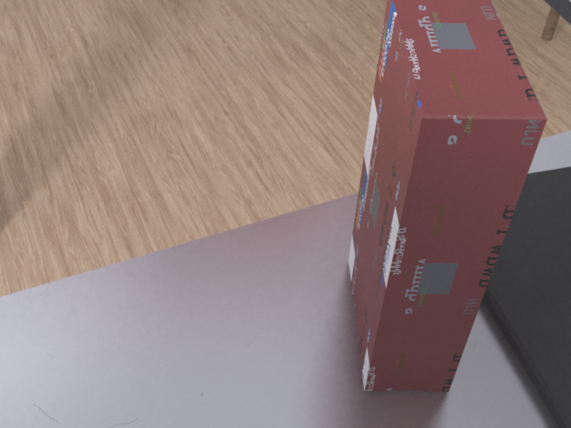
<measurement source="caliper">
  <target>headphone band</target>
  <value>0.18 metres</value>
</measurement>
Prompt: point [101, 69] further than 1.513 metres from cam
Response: Yes

